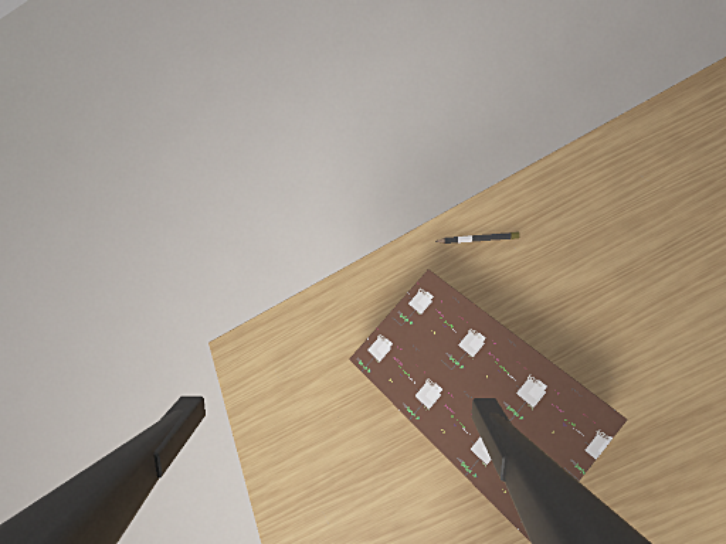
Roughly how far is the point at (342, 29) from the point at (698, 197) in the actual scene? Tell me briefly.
2023mm

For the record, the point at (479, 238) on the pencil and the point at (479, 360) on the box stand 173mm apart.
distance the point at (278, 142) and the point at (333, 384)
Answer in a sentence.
I get 1521mm.

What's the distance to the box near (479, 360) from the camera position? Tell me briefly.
Depth: 382mm.

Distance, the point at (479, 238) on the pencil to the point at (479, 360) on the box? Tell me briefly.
Based on your figure, 173mm.

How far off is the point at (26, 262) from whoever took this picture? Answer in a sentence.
It's 1893mm away.

